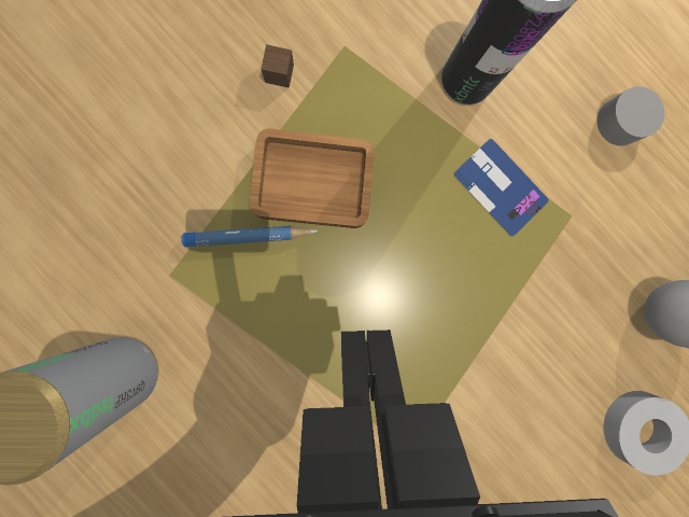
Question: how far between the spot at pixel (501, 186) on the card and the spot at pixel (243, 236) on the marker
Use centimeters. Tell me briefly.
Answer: About 25.4 centimeters, straight-line.

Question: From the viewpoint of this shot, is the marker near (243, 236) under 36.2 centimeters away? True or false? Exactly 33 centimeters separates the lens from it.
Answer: True.

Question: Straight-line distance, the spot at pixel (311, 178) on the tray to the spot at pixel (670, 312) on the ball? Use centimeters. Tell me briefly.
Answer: 34.8 centimeters

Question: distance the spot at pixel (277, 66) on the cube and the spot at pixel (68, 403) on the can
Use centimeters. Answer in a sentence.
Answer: I get 30.6 centimeters.

